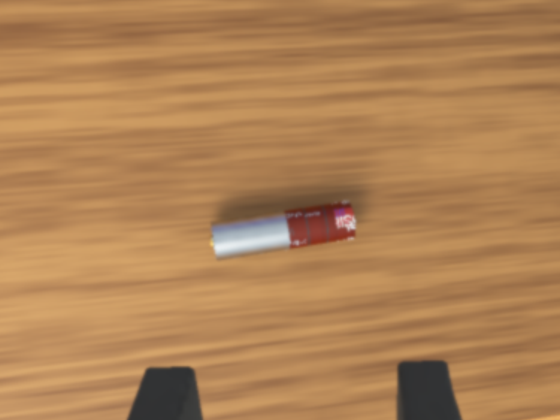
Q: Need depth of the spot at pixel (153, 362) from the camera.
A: Estimated at 32.3 cm.
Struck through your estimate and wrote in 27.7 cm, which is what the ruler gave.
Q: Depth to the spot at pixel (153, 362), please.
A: The depth is 27.7 cm.
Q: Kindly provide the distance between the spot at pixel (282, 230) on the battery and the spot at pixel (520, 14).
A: Straight line: 14.2 cm.
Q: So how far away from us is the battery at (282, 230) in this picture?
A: The camera is 26.6 cm from the battery at (282, 230).
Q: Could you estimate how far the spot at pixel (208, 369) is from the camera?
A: The camera is 27.9 cm from the spot at pixel (208, 369).
